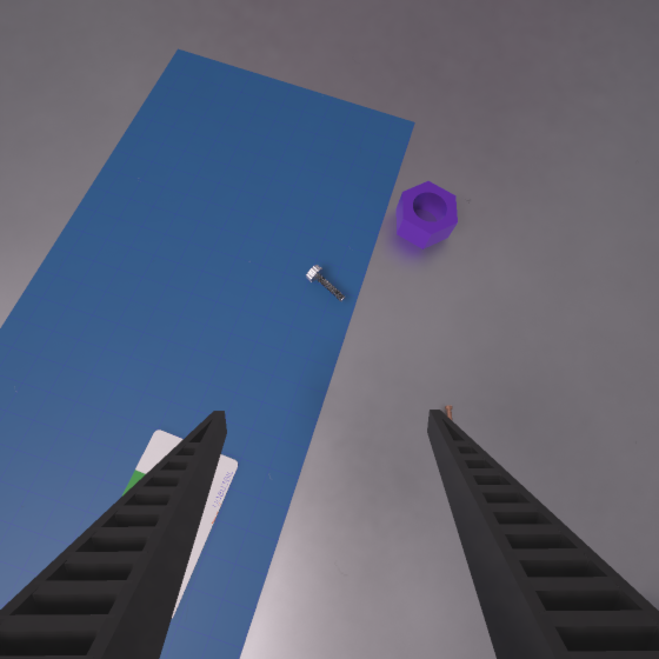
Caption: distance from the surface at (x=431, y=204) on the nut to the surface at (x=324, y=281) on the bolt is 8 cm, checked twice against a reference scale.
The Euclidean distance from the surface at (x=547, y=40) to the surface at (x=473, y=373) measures 26 cm.
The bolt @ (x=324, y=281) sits 22 cm from the camera.
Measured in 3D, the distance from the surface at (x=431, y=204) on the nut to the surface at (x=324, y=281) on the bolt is 8 cm.
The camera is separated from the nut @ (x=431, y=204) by 24 cm.
